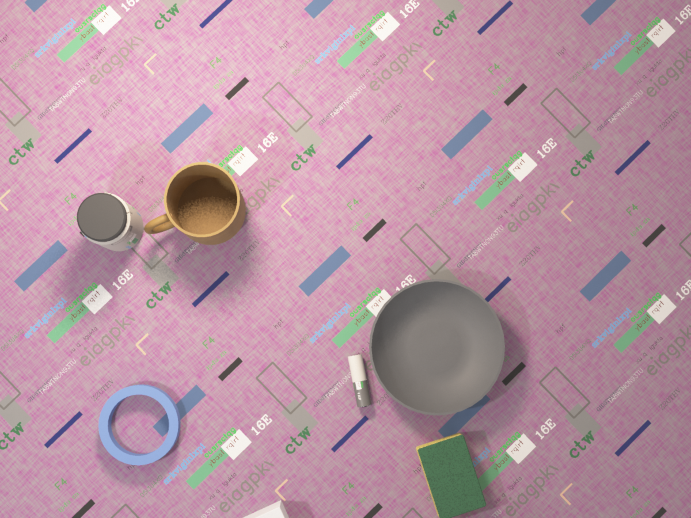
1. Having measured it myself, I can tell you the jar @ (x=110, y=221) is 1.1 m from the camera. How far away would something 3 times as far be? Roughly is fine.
3.3 m
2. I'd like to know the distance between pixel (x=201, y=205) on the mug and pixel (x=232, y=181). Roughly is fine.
0.1 m
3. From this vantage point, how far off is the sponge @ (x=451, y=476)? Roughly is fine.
1.2 m
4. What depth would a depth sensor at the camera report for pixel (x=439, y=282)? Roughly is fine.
1.2 m
